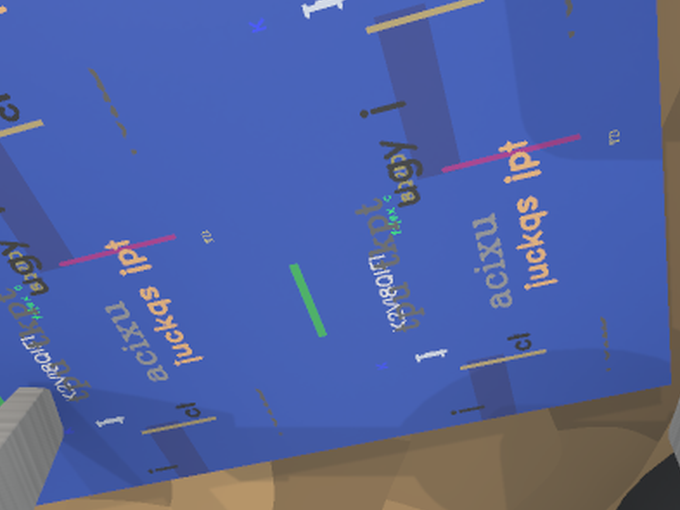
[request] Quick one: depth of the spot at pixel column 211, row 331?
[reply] Roughly 0.102m.
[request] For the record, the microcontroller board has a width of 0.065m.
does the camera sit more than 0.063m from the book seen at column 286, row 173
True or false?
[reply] true
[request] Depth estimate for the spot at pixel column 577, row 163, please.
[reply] The depth is 0.084m.
